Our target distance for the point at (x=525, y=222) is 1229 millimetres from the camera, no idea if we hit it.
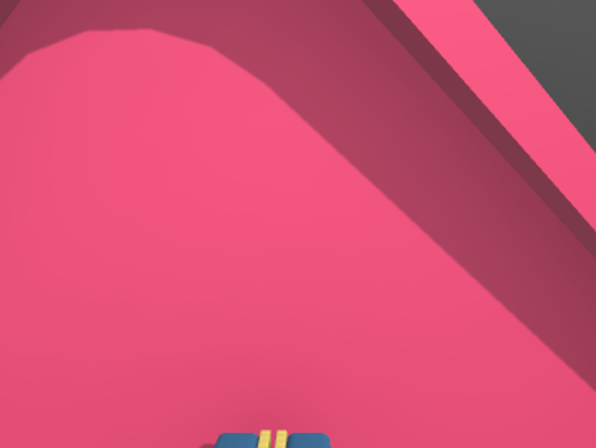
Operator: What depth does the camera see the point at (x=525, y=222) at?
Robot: 86 millimetres.
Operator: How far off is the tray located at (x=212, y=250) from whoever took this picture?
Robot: About 81 millimetres from the camera.
